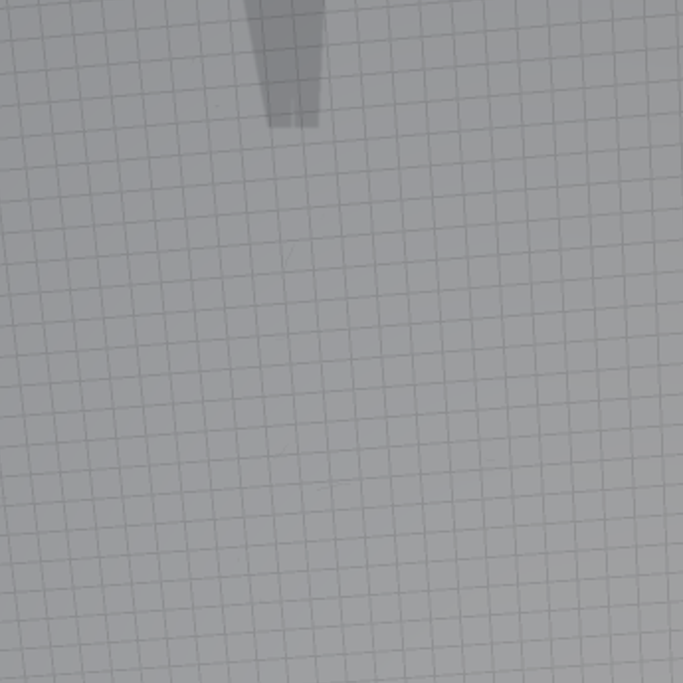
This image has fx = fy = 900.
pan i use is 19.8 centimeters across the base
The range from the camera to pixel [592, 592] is 28.1 centimeters.
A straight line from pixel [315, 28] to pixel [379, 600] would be 17.5 centimeters long.
